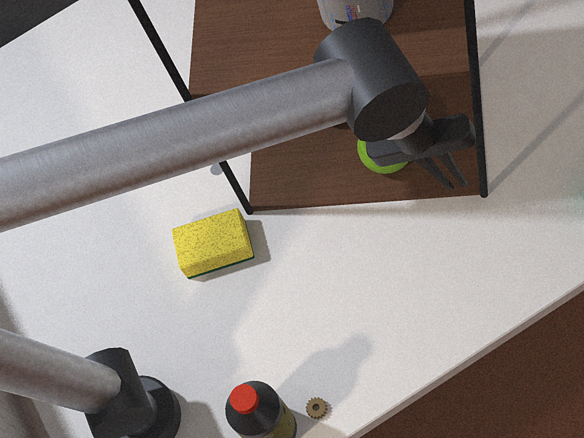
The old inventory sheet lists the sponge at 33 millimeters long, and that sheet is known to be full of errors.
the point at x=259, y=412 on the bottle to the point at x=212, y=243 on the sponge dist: 273 millimeters.
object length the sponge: 97 millimeters.
